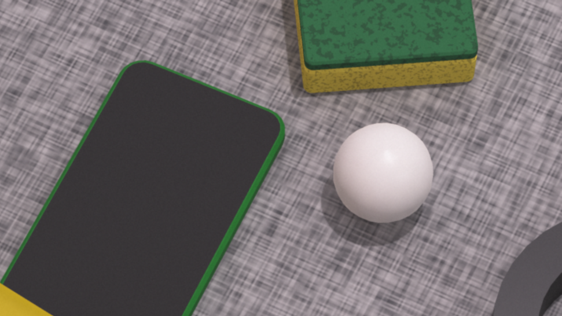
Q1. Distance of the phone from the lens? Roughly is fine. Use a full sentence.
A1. The phone is at a depth of 1.11 m.

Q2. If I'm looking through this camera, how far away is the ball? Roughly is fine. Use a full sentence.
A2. The range from the camera to the ball is 1.09 m.

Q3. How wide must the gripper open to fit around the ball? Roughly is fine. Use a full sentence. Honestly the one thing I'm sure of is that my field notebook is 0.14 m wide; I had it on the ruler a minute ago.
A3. Measured across, the ball comes to 0.04 m.

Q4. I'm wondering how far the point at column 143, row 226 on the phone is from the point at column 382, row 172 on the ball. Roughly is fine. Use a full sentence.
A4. The segment joining the point at column 382, row 172 on the ball and the point at column 143, row 226 on the phone has a length of 0.1 m.

